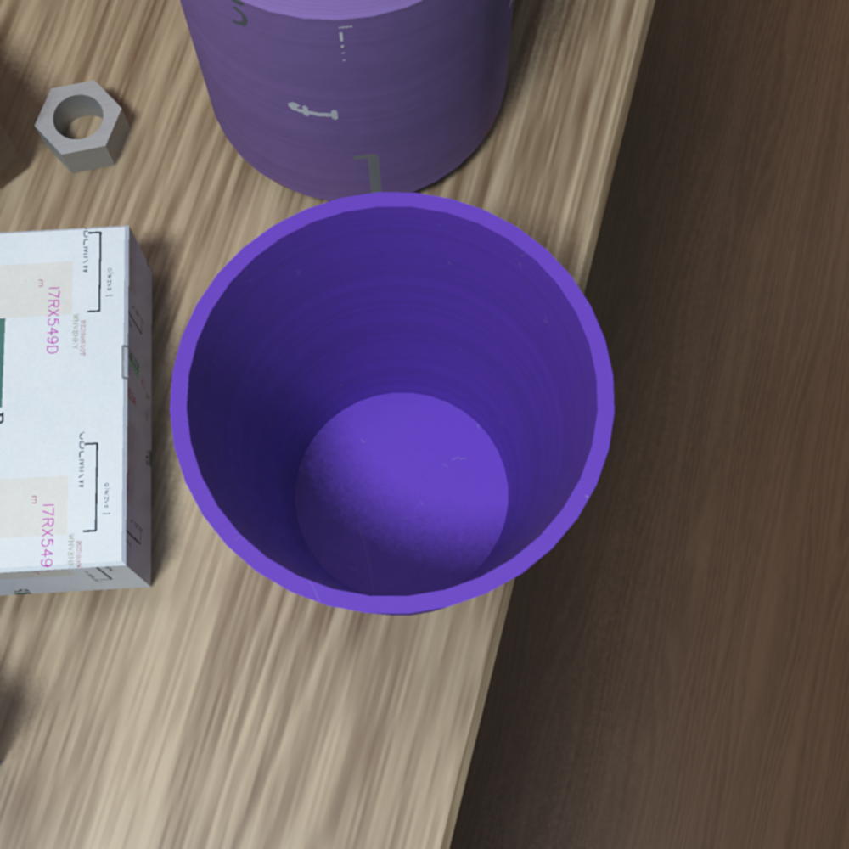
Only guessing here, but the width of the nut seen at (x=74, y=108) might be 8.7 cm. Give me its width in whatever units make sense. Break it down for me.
Depth ≈ 33.5 cm
Edge pixels: (50, 90), (116, 161)
Apparent size = √((116 − 50)² + (161 − 90)²) = 97 px
Focal length ≈ 1320 px
Real size = depth × apparent size / focal length = 33.5 × 97 / 1320 = 2.5 cm
